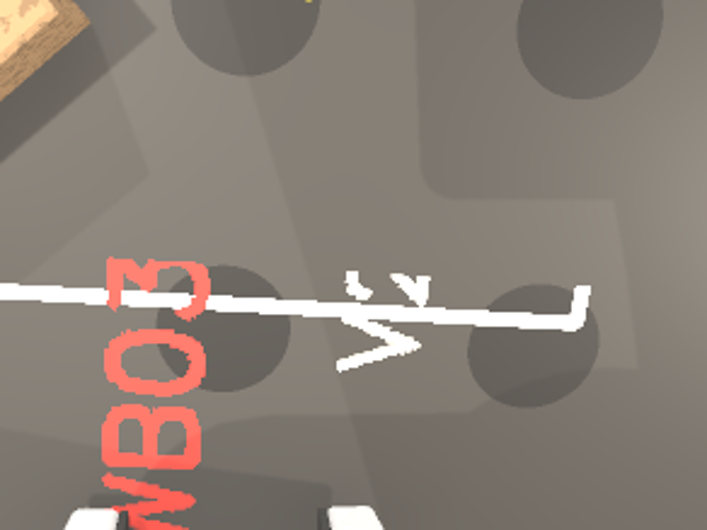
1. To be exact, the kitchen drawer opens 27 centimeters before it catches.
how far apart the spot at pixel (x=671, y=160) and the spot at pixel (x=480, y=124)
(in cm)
3.1
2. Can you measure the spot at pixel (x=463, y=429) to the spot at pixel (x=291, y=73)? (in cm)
6.6
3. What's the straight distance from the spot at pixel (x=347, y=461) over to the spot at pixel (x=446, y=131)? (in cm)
5.7
